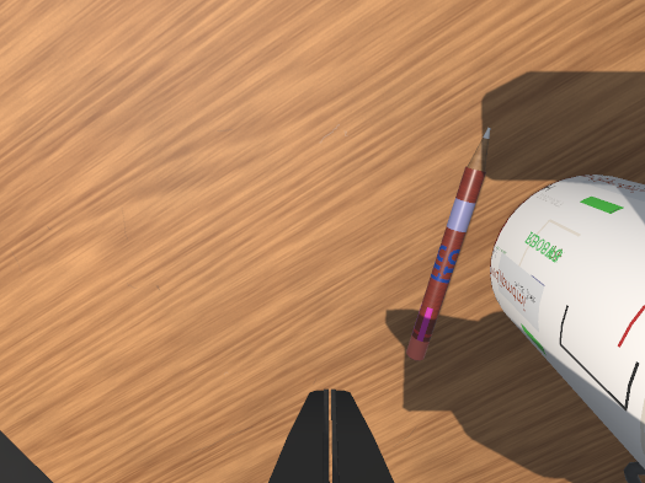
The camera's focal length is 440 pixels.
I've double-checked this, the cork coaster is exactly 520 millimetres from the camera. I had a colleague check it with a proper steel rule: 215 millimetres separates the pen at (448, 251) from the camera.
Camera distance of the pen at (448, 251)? 215 millimetres.
